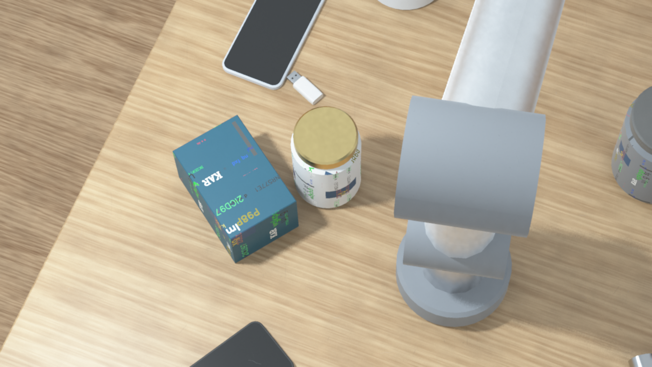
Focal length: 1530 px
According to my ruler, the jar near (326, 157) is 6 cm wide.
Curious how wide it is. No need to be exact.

6 cm

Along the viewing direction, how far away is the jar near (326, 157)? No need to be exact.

Around 132 cm

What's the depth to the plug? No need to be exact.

Around 145 cm

